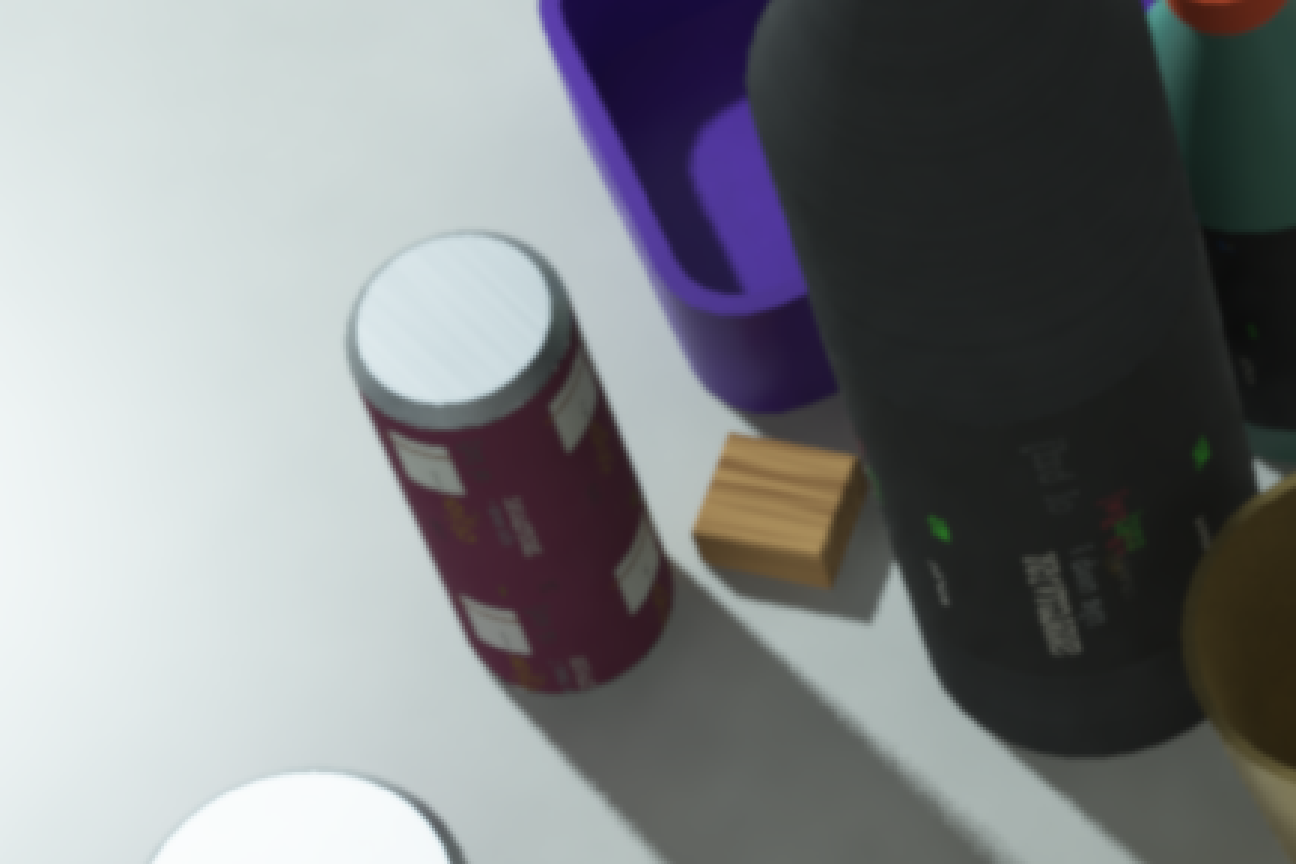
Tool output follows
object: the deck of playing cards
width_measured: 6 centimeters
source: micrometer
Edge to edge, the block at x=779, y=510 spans 4 centimeters.
